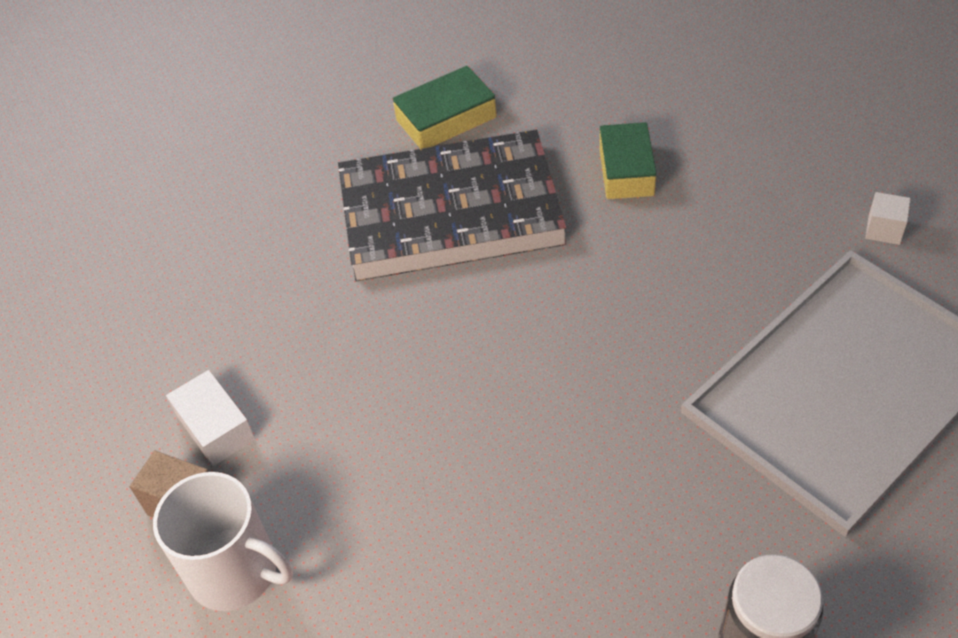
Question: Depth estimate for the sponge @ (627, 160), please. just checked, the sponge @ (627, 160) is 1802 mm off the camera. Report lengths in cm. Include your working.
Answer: Depth ≈ 180.2 cm (as stated)
Answer: 180.2 cm
